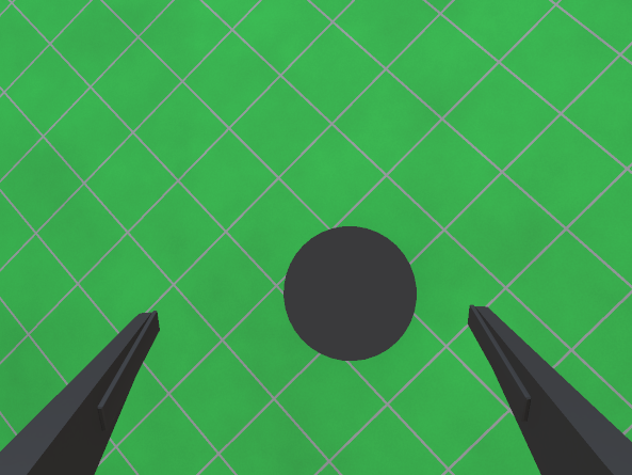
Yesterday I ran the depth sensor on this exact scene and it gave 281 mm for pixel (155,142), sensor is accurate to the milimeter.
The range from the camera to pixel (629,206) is 235 mm.
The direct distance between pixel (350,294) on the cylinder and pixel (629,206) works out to 149 mm.
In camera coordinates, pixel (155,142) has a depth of 281 mm.
